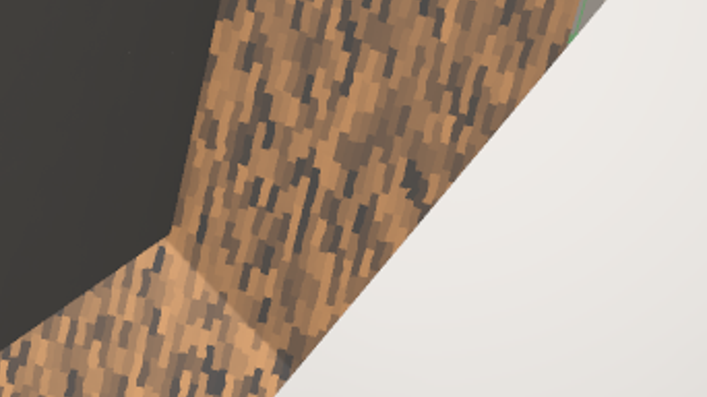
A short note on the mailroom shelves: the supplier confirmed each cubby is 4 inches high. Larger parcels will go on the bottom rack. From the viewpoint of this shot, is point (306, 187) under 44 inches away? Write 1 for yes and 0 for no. 1
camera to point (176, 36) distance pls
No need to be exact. 32 inches
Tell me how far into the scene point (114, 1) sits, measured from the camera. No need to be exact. 25 inches
